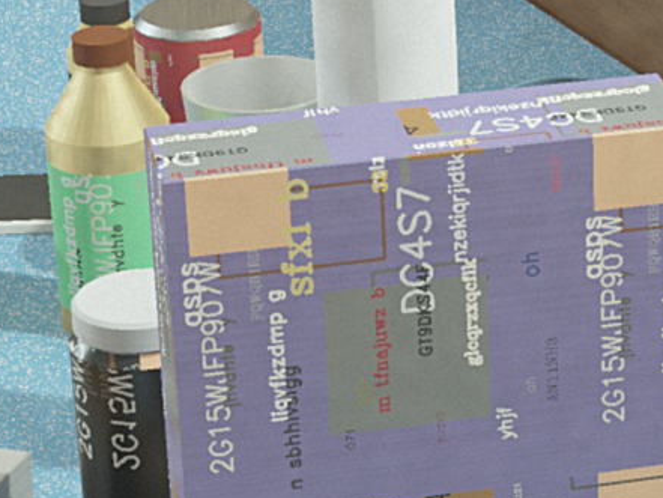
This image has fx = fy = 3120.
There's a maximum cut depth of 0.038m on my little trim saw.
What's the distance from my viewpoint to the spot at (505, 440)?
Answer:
About 1.175m.
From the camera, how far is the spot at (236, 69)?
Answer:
The spot at (236, 69) sits about 1.737m away.
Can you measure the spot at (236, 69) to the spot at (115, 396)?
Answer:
Close to 0.403m.
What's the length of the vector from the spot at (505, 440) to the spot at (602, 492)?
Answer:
Roughly 0.046m in a straight line.
